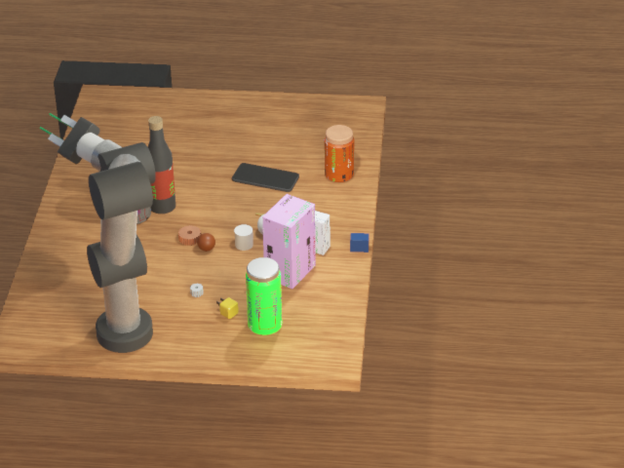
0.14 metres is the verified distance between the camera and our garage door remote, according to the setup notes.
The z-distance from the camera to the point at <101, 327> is 3.3 metres.
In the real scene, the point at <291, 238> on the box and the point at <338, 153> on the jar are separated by 0.39 metres, point to point.
